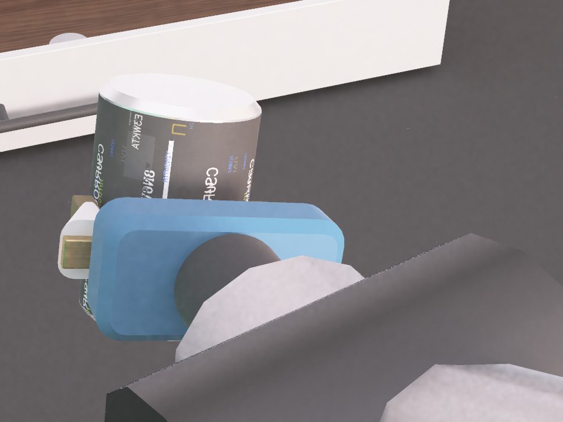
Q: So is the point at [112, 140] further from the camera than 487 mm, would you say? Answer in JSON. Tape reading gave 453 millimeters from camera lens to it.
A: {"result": false}
